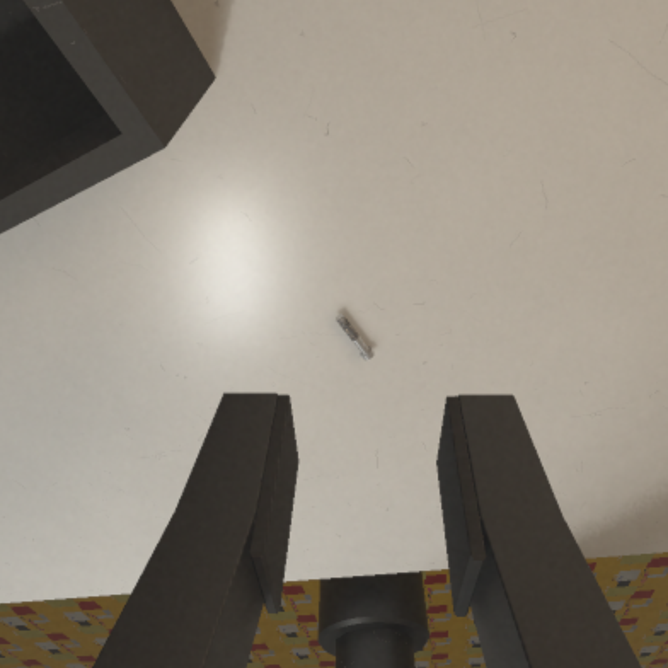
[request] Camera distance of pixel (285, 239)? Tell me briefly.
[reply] Roughly 19.7 cm.
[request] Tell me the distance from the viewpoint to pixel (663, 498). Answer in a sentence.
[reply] I'd say 30.8 cm.
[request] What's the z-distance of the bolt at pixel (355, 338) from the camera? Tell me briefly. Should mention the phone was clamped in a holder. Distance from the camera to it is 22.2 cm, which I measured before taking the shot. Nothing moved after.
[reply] From what you told me, 22.2 cm.
